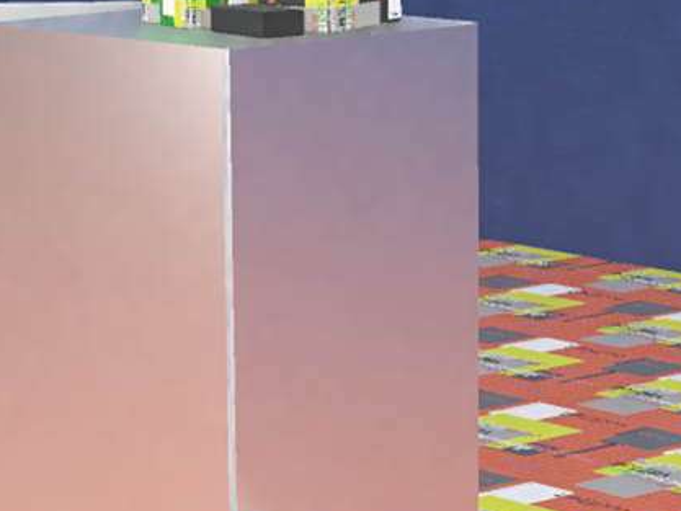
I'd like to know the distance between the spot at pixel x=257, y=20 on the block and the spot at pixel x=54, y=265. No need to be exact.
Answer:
24 cm
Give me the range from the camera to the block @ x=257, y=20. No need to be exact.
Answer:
222 cm
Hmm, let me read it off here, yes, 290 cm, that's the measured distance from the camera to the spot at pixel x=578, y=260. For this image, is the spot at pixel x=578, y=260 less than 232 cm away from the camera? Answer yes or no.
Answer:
no
